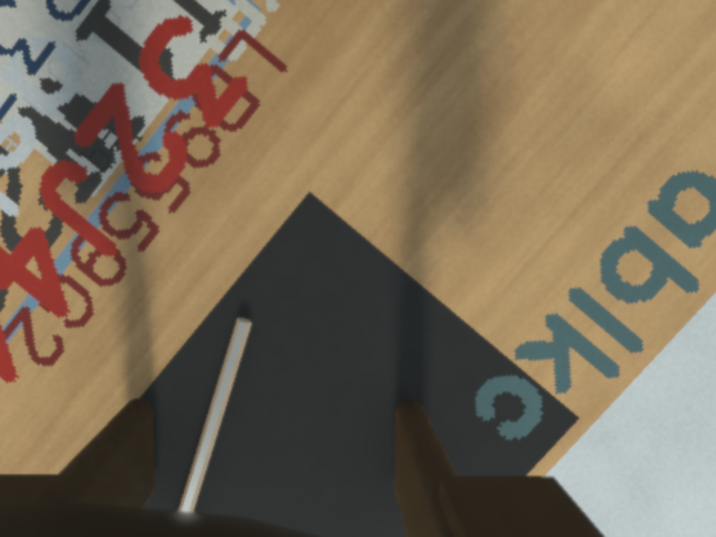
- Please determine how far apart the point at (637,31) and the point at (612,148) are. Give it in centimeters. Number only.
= 2.3
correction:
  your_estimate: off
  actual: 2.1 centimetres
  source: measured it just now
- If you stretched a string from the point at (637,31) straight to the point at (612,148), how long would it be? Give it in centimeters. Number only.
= 2.1
